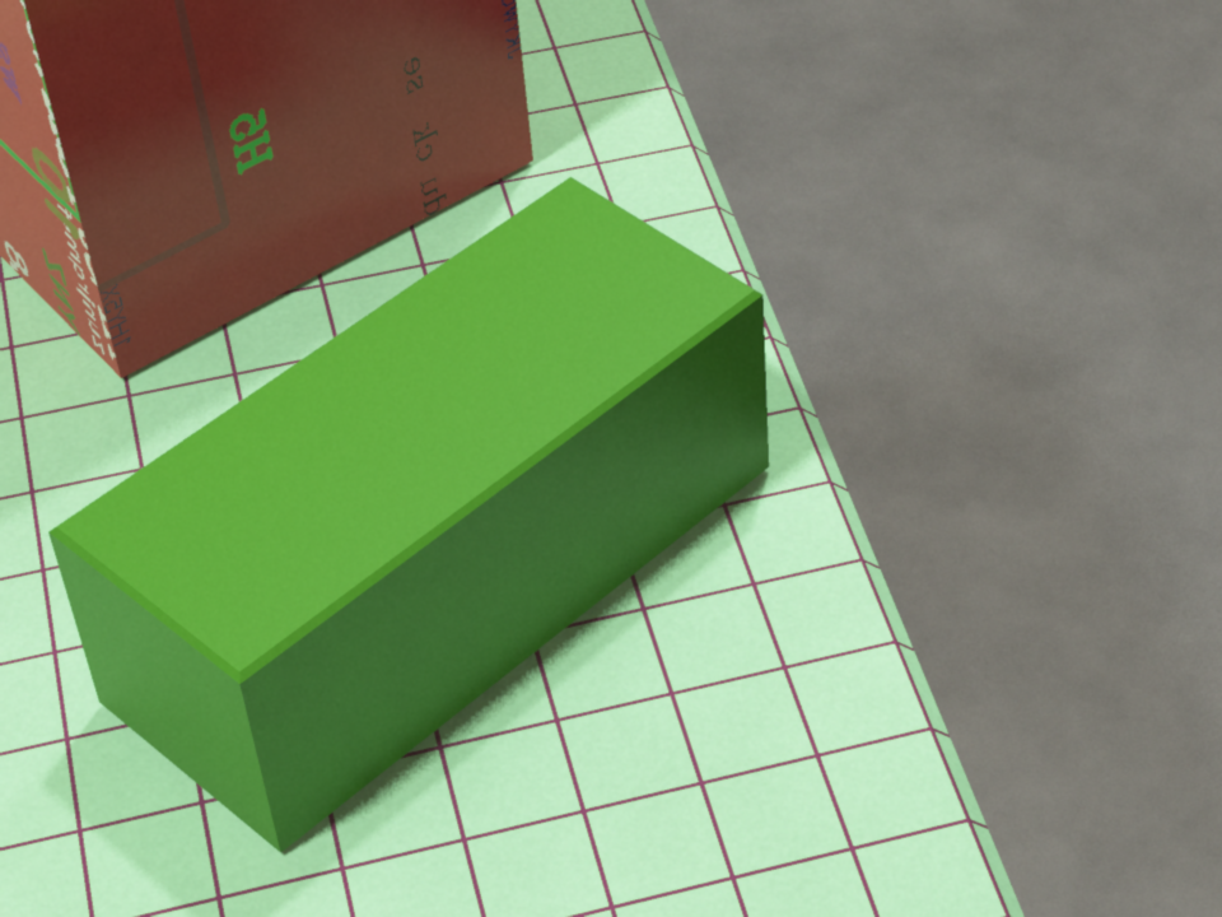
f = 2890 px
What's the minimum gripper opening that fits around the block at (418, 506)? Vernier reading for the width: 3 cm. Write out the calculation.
Actual size ≈ 3.0 cm (from the question)
So the width is 3.0 cm.
